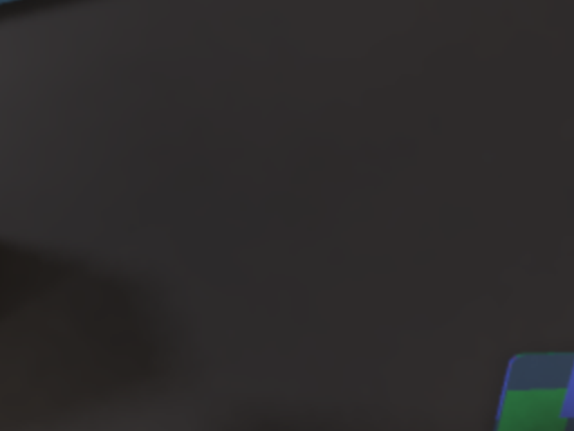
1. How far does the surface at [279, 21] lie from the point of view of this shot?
Seen from the camera, the surface at [279, 21] lies at a depth of 12.4 centimeters.
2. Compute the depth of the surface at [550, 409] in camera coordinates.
Relative to the camera, the surface at [550, 409] sits at a depth of 16.9 centimeters.
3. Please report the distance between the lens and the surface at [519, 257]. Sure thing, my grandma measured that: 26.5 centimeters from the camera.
The camera sees the surface at [519, 257] at a depth of 26.5 centimeters.
